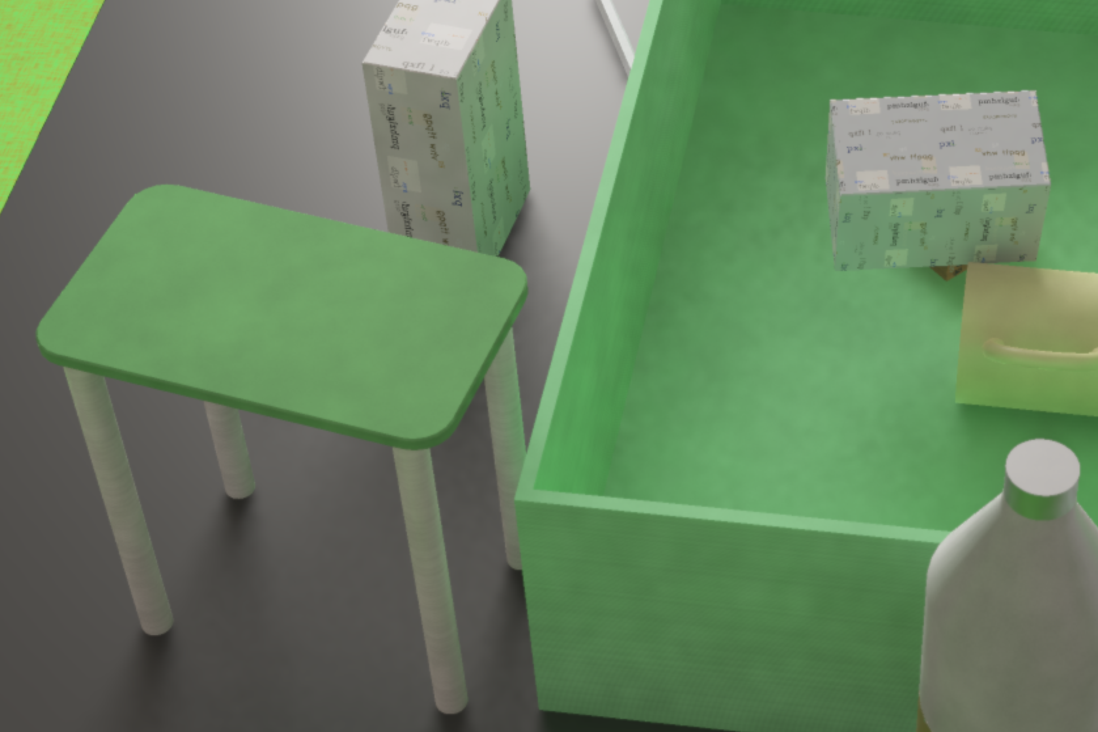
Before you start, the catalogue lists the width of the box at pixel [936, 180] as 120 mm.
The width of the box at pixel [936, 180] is 120 mm.
